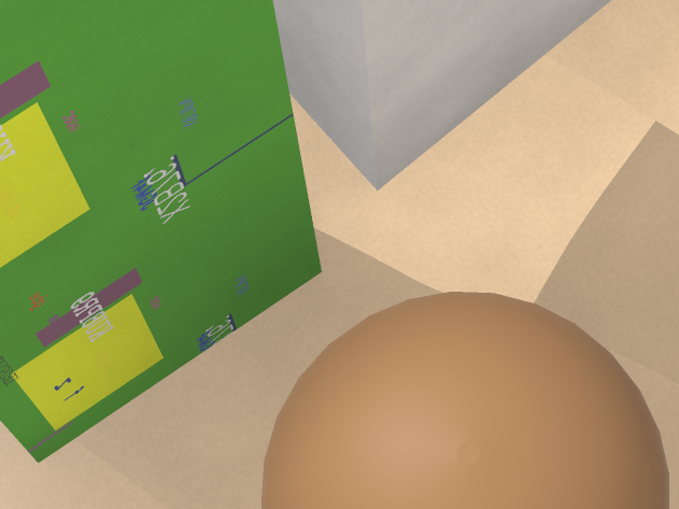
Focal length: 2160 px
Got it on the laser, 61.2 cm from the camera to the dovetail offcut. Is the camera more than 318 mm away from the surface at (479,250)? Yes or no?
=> yes
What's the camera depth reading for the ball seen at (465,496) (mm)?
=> roughly 322 mm
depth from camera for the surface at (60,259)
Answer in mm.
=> roughly 313 mm
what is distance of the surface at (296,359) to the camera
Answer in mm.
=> roughly 397 mm
